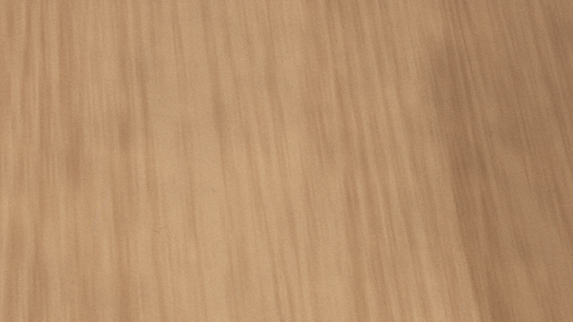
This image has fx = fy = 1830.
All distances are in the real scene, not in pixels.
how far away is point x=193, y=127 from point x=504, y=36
0.163 metres.
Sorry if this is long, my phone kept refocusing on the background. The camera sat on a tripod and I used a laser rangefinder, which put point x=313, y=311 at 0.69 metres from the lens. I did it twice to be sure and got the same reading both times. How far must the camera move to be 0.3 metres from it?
0.39 metres.
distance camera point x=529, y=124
0.782 metres.
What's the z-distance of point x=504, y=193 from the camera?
0.754 metres.
